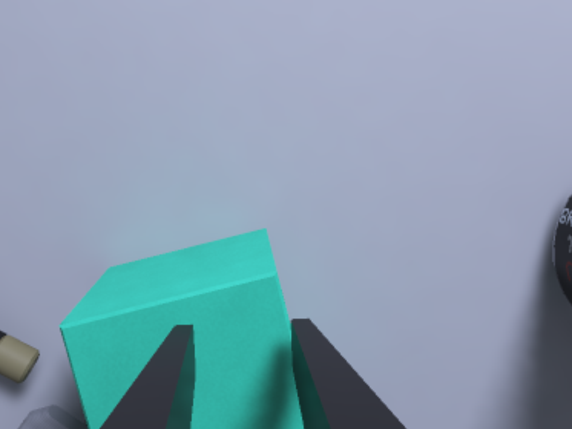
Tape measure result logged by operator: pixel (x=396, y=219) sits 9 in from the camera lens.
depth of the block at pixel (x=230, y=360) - 6.5 in
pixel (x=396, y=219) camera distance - 9 in
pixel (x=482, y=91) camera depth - 8.8 in
